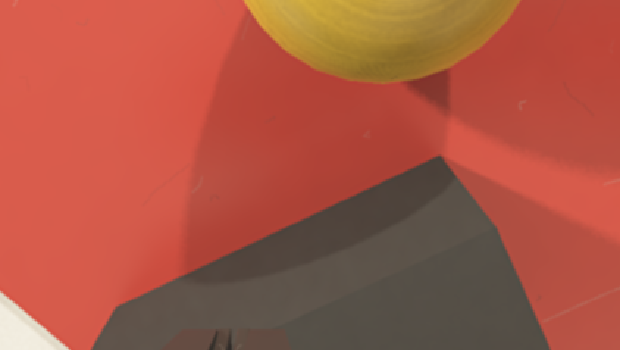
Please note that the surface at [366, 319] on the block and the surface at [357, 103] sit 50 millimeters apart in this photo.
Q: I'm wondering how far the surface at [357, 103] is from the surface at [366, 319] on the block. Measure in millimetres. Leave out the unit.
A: 50
